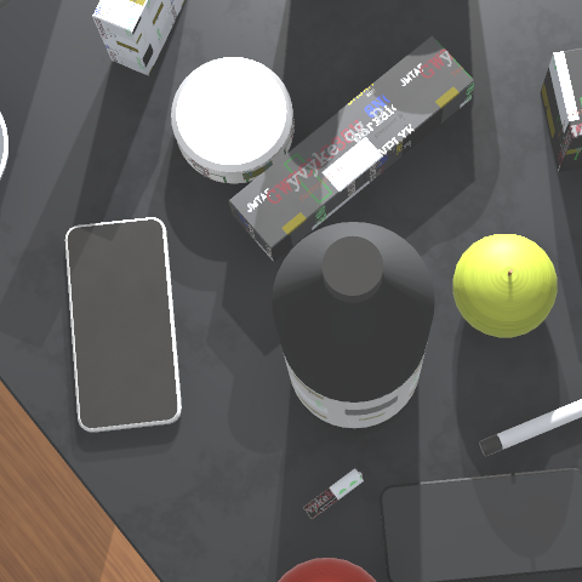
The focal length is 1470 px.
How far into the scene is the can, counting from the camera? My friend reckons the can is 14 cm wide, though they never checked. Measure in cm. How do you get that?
Physical span ≈ 8.6 cm
Edge pixels: (185, 156), (280, 79)
Span in the image = √((280 - 185)² + (156 - 79)²) = 122 px
Depth = focal length · physical span / span in the image = 1470 · 8.6 / 122 = 103.6 cm
